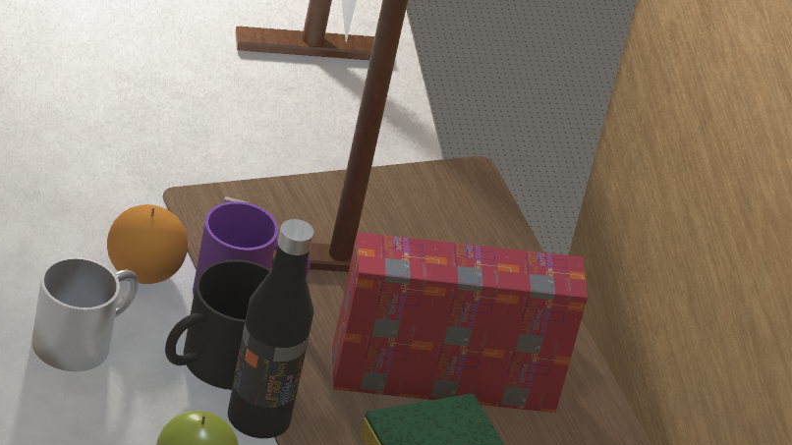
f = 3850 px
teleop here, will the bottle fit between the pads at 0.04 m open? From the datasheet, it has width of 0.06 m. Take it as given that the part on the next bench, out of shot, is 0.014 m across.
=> No
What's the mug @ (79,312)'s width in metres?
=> 0.08 m
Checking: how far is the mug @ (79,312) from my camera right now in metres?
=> 3.61 m
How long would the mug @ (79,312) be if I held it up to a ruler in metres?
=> 0.11 m
